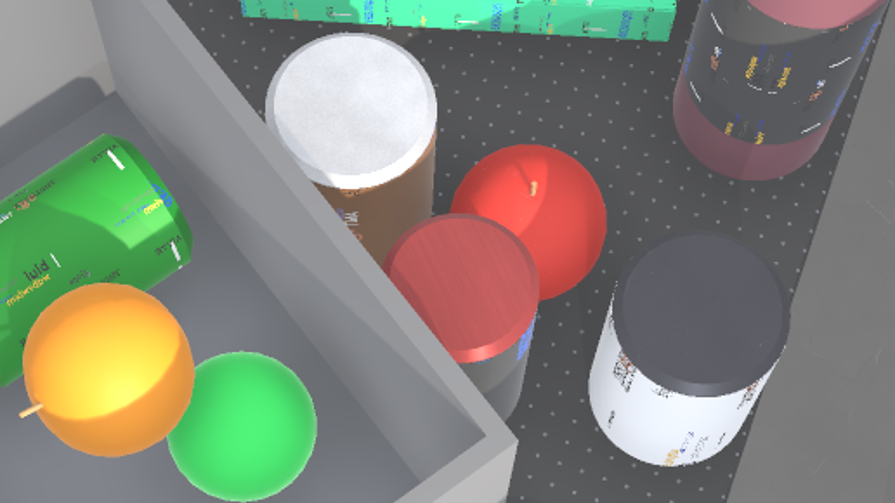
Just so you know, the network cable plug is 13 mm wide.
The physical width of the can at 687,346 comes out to 70 mm.
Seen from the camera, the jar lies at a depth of 878 mm.
